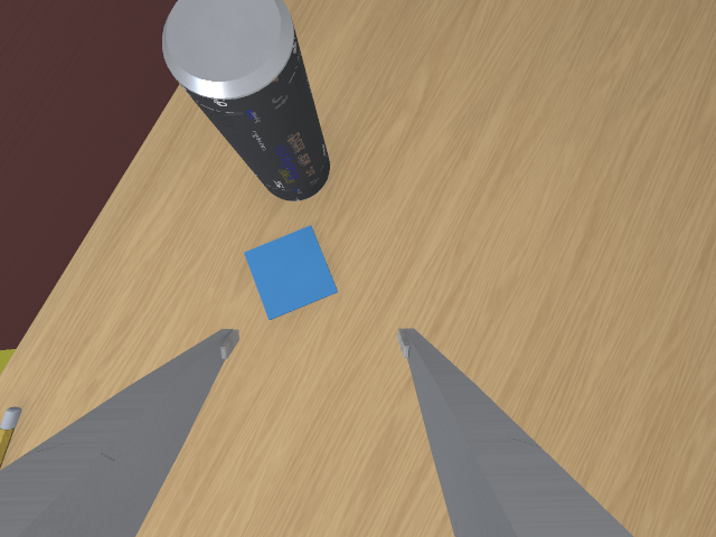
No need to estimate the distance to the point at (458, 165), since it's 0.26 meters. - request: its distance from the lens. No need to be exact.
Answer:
0.26 meters.
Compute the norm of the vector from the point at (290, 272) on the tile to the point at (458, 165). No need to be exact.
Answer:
It comes to 0.15 meters.
